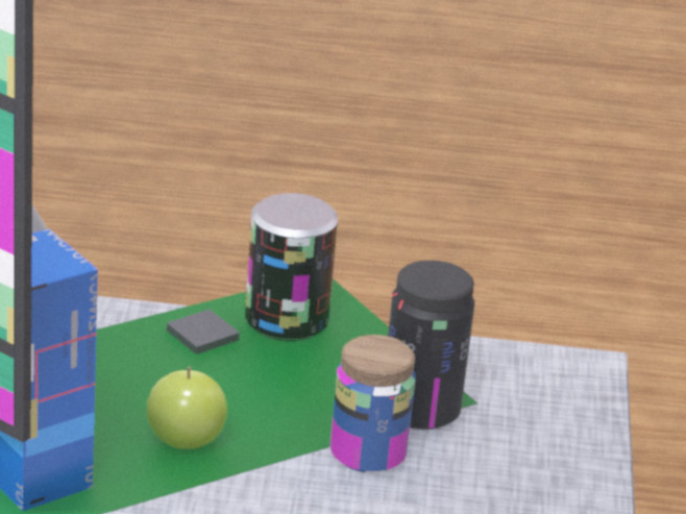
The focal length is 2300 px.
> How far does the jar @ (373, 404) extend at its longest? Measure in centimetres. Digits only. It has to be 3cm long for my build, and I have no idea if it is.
11
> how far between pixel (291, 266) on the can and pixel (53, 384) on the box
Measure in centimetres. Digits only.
31
